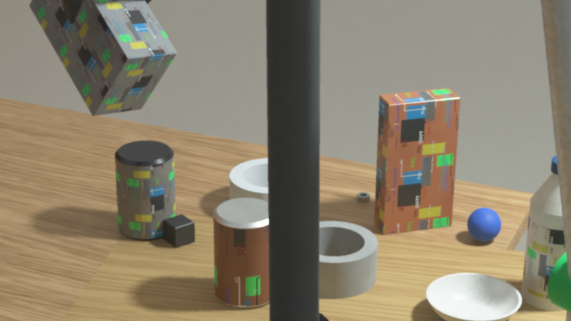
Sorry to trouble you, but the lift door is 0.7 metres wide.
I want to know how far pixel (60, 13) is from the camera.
Close to 1.5 metres.

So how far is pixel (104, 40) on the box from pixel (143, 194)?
It's about 0.27 metres.

